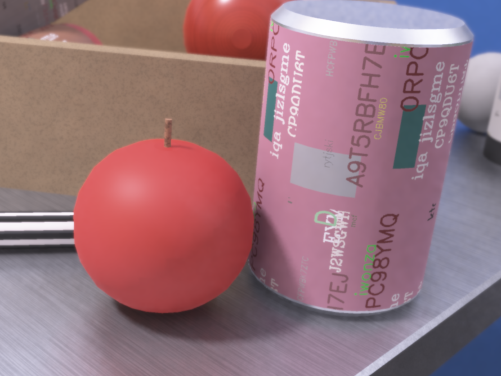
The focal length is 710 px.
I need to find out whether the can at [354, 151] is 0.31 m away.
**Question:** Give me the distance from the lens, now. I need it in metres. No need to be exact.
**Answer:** 0.24 m

